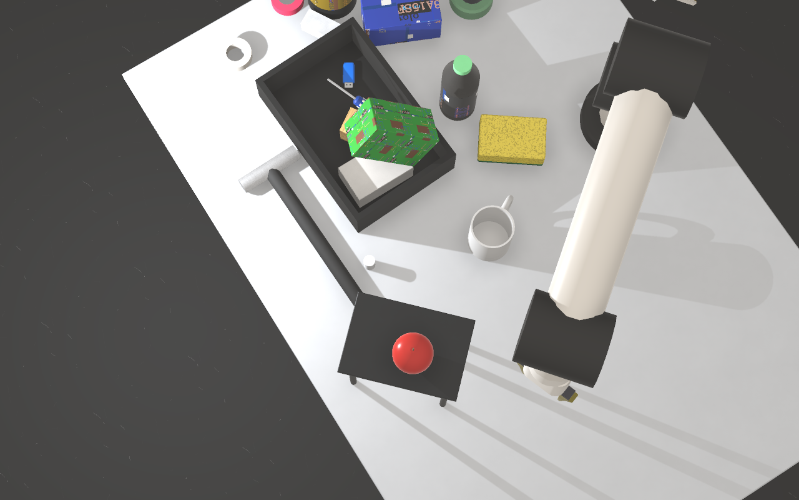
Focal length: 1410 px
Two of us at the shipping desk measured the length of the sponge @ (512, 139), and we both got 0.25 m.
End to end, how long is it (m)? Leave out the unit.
0.25
